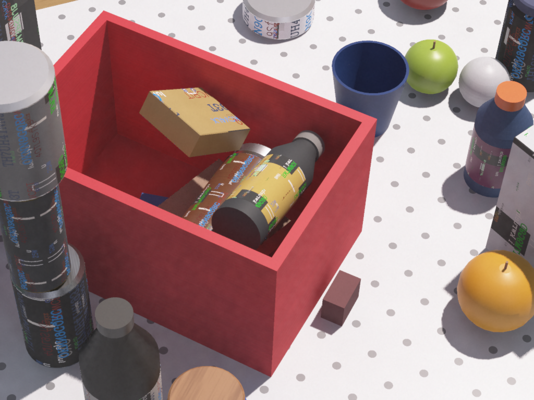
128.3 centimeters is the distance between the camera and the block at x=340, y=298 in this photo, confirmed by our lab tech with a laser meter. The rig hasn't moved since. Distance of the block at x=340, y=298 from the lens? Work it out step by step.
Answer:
Distance from the camera ≈ 128.3 cm (given)
Answer: 128.3 cm
